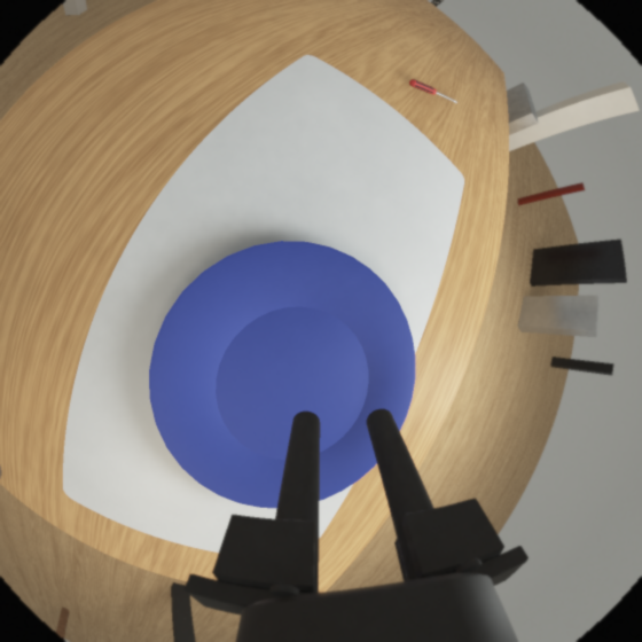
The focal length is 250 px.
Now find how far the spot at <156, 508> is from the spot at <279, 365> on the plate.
17.9 cm.
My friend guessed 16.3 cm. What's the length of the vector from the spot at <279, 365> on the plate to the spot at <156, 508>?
17.9 cm.
